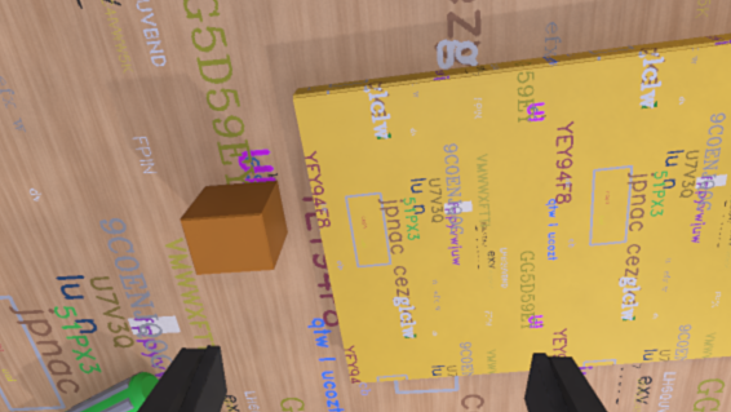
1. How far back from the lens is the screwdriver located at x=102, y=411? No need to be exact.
That's 26 cm.
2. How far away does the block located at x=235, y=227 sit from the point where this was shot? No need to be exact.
About 19 cm from the camera.
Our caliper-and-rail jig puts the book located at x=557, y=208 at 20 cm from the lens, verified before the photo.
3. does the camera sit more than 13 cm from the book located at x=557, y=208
Yes.
